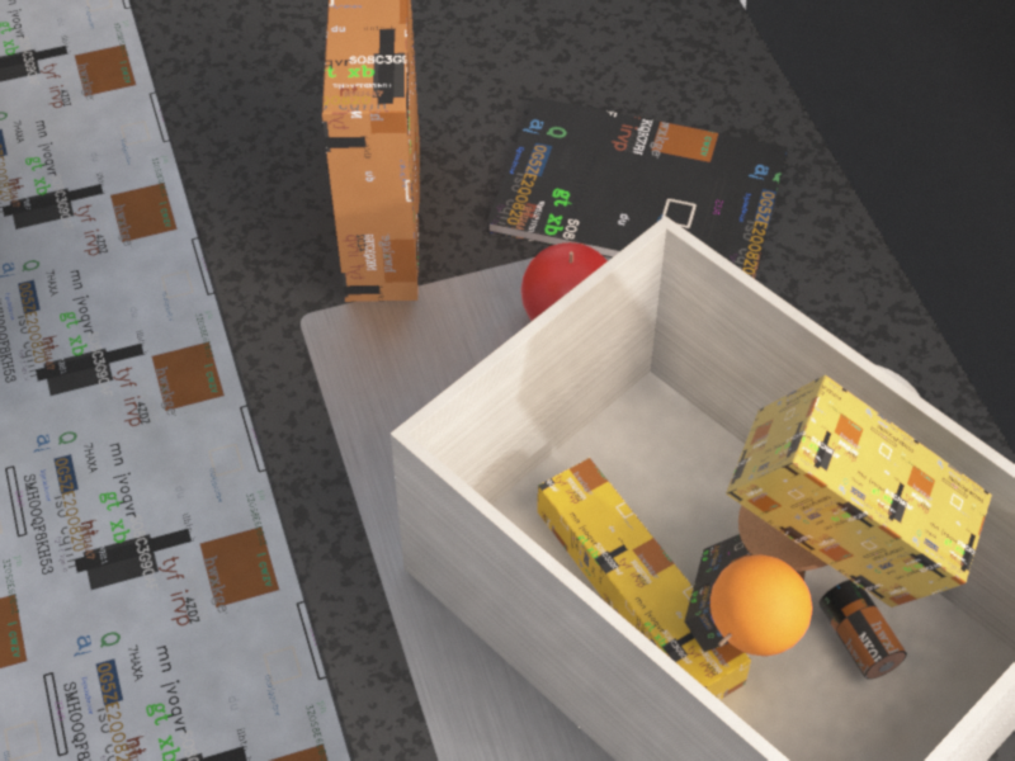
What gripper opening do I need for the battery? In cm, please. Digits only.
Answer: 3.2
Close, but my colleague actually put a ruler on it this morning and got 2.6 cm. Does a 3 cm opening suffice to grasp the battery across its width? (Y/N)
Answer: Y
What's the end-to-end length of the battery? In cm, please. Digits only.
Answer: 5.4
